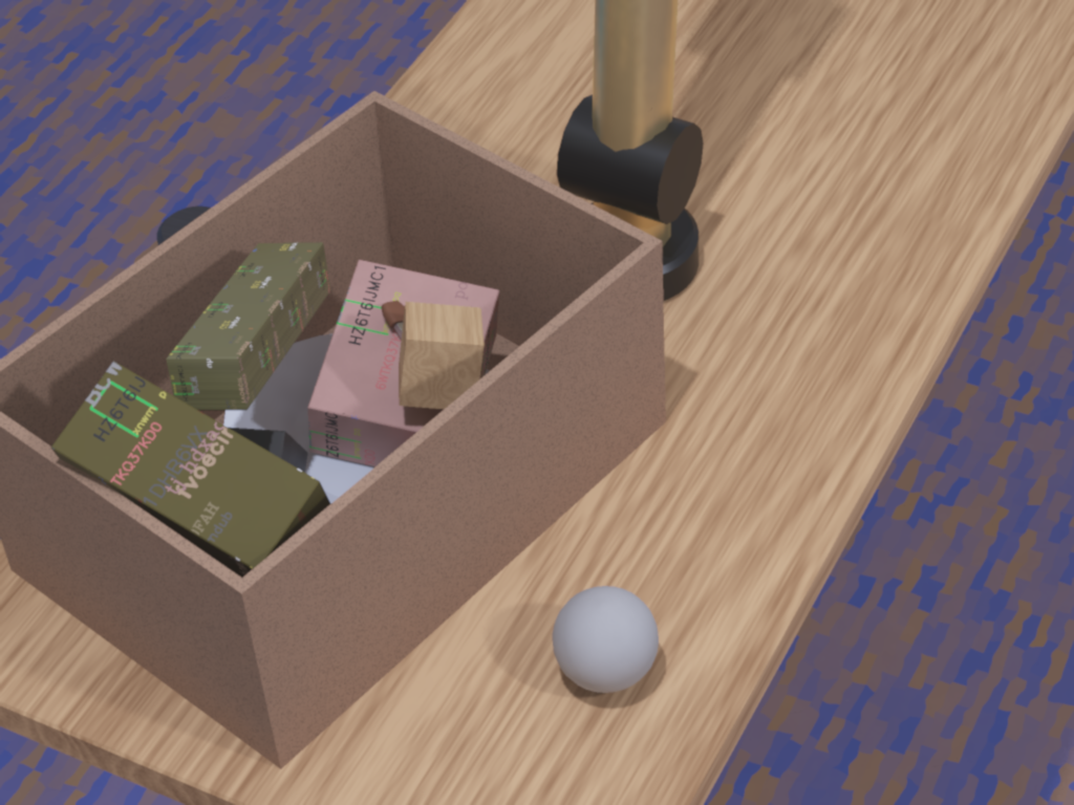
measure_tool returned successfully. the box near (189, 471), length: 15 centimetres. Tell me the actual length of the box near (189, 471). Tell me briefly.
15 centimetres.
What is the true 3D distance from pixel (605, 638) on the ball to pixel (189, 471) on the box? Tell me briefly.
It comes to 27 centimetres.
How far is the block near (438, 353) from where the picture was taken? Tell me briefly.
147 centimetres.
